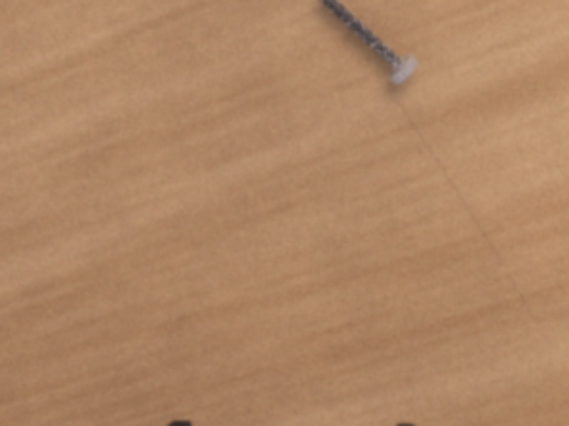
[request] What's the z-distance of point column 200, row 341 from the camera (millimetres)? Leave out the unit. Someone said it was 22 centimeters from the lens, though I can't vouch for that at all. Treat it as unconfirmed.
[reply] 265
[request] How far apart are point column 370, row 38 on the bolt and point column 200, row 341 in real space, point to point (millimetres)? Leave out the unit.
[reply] 94
